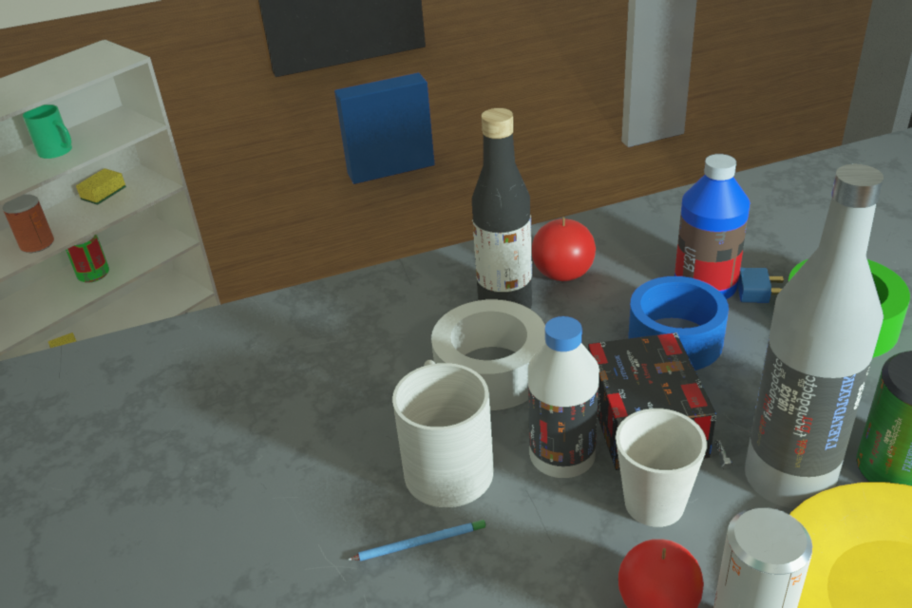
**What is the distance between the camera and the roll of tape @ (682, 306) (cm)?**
96.8 cm.

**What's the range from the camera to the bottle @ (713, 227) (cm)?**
93.9 cm.

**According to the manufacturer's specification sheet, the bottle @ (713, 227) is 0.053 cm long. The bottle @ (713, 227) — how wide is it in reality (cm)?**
6.6 cm.

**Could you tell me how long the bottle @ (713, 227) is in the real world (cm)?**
0.053 cm can't be right. It looks like about 13.6 cm.

